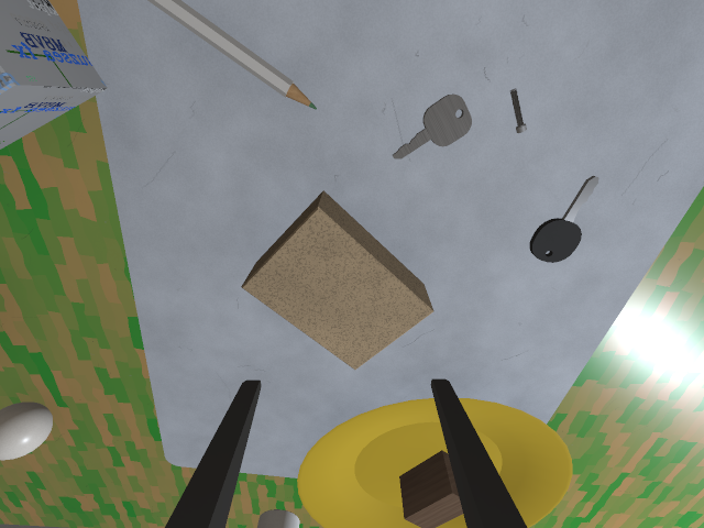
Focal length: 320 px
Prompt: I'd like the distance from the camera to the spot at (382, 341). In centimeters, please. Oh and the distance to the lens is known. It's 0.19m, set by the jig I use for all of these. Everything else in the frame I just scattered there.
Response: 19 cm

